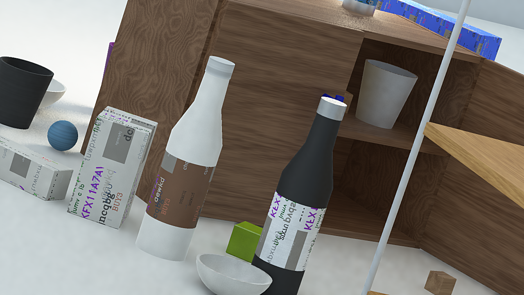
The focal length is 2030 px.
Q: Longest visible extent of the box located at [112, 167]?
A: 0.14 m
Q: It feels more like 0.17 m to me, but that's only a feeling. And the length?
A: 0.14 m
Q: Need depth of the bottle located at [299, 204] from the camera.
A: 2.23 m
